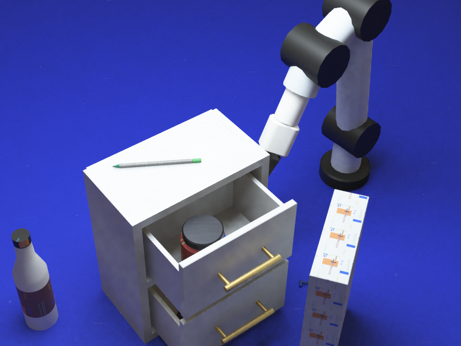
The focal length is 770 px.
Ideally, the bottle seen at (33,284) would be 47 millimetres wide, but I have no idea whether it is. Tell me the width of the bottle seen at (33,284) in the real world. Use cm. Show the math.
Depth ≈ 133.4 cm
Edges: (15, 284), (48, 274)
Size in the image = sqrt((48 - 15)^2 + (284 - 274)^2) = 34 px
Real size = depth * size in the image / focal length = 133.4 * 34 / 770 = 5.9 cm
